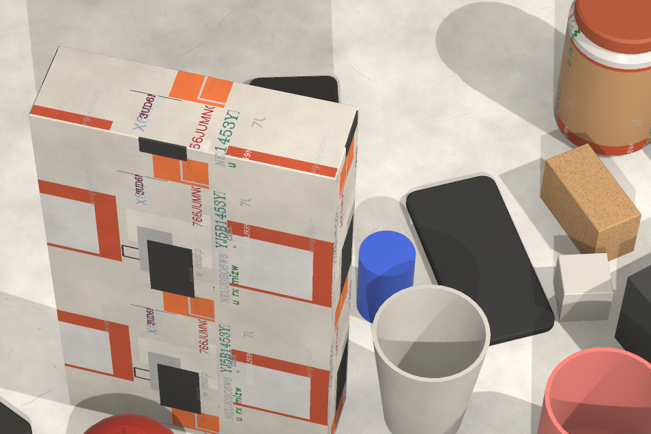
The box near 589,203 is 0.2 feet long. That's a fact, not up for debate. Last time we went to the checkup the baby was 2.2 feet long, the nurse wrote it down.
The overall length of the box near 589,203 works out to 0.2 feet.
